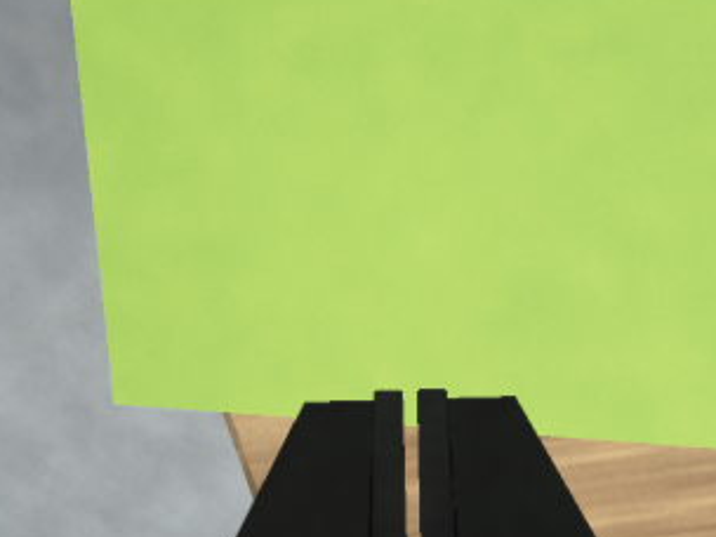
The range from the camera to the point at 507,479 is 83 mm.
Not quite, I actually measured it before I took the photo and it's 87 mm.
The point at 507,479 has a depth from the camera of 87 mm.
